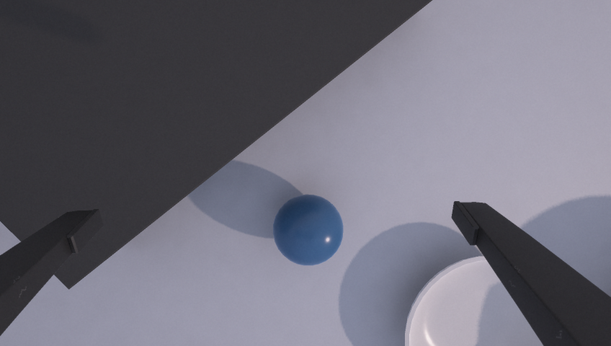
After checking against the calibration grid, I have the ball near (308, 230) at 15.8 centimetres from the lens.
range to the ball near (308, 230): 15.8 centimetres.
